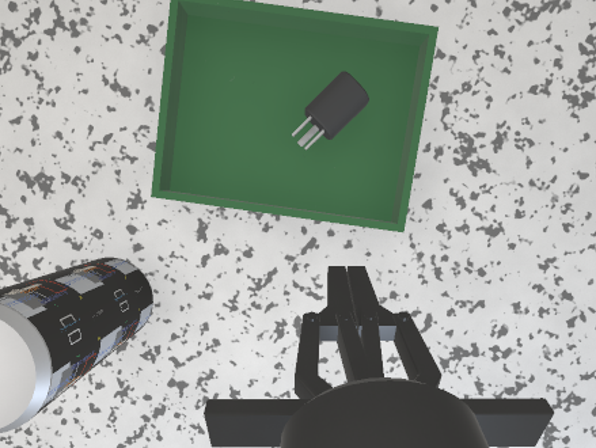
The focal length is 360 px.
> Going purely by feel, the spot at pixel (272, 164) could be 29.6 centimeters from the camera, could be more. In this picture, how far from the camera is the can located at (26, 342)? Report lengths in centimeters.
16.2
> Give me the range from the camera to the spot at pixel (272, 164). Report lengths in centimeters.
27.1
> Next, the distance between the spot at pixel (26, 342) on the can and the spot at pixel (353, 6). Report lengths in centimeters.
28.7
